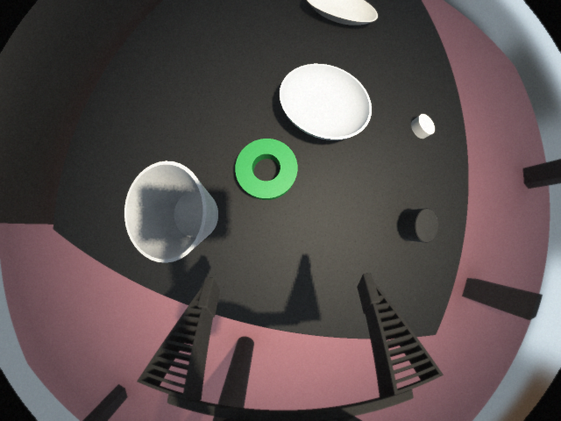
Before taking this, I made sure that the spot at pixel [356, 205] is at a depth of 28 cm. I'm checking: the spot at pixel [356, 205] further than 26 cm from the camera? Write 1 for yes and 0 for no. 1
